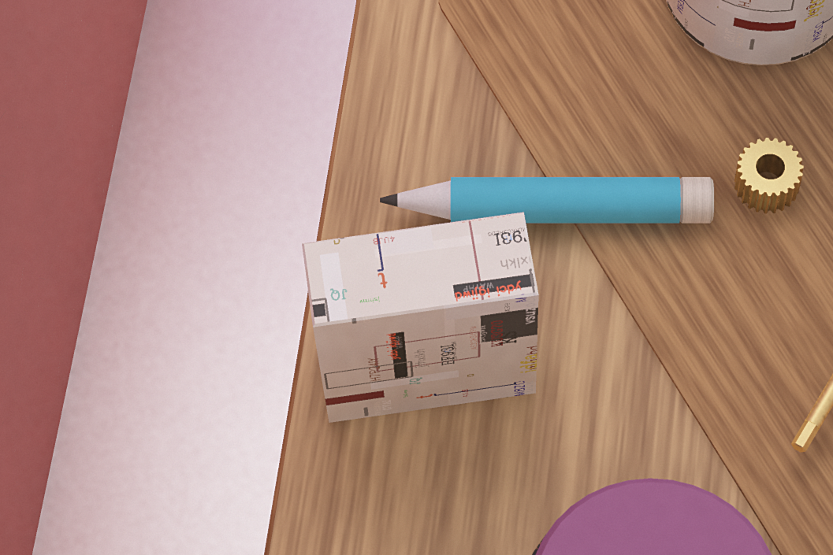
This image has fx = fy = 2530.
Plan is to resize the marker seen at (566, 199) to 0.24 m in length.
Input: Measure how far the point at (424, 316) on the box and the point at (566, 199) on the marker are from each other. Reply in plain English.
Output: The straight-line distance between the point at (424, 316) on the box and the point at (566, 199) on the marker is 0.11 m.
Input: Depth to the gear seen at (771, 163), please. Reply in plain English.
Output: The distance from the camera to the gear seen at (771, 163) is 0.94 m.
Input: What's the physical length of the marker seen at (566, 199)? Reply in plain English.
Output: The span of the marker seen at (566, 199) along its longest direction is 0.12 m.
